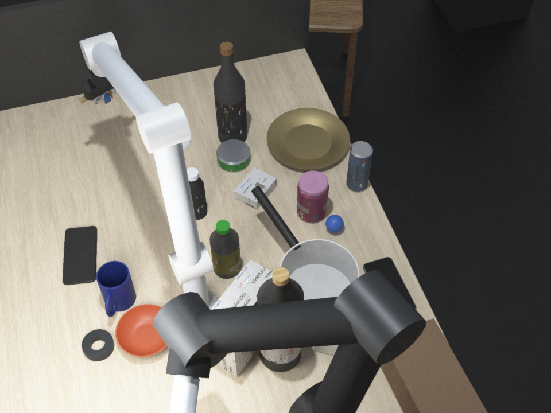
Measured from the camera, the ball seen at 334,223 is 5.7 ft away.
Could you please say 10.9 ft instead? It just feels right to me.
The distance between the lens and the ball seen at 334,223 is 5.7 ft.
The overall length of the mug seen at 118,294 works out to 0.4 ft.
